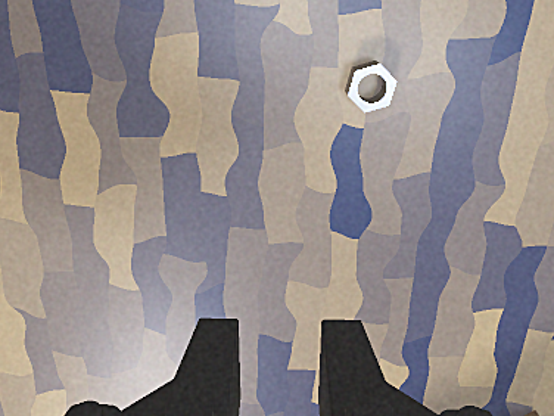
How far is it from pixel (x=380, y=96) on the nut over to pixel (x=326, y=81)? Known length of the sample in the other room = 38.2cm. Around 2.1cm.
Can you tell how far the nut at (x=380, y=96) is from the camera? Around 20.3cm.
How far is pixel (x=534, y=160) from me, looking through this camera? Around 22.1cm.
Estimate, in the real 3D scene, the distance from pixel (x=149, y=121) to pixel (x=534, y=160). Around 15.5cm.
